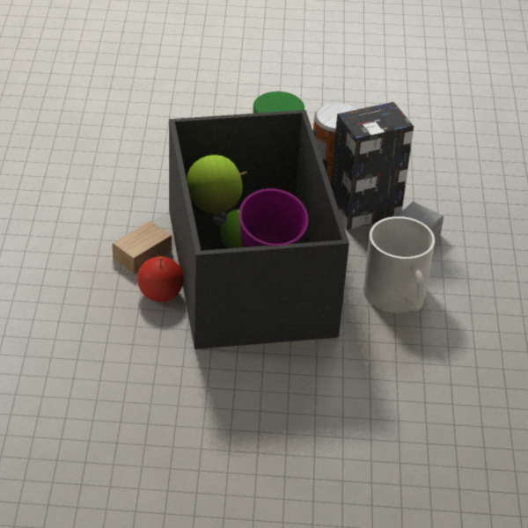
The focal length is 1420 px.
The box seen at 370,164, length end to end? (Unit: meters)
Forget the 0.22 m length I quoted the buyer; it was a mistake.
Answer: Around 0.18 m long.
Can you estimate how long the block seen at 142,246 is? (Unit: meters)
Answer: Around 0.08 m long.
